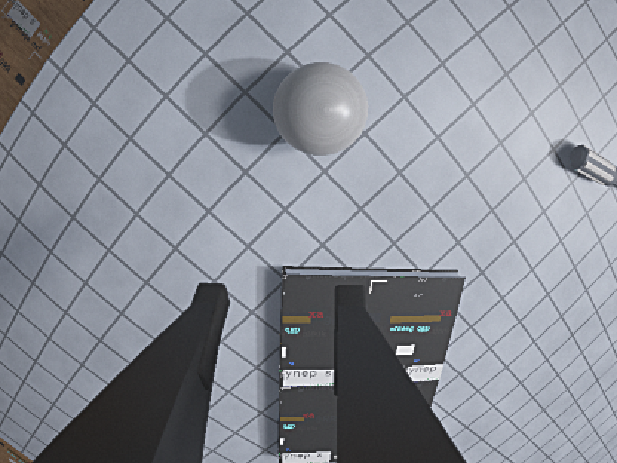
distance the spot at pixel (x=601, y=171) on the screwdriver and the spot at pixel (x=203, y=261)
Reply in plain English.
The distance is about 32.6 cm.
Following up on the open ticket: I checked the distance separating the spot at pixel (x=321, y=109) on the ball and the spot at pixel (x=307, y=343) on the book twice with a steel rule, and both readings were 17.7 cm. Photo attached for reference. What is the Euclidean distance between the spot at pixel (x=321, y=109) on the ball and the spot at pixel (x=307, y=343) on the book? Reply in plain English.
It comes to 17.7 cm.
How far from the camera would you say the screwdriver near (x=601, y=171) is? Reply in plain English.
The depth is 26.4 cm.
